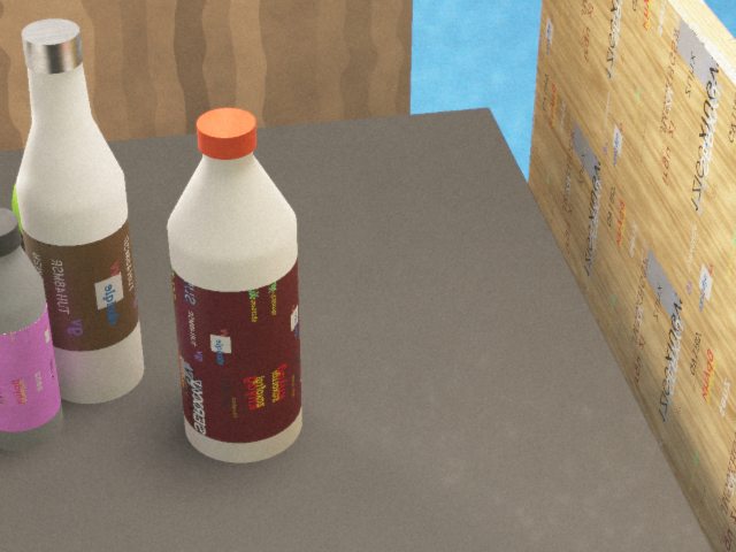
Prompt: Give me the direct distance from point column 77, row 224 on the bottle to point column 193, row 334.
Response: 3.5 inches

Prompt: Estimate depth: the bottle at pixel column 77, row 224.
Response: 33 inches

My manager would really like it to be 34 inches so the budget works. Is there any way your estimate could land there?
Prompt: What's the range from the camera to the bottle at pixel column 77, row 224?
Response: 33 inches

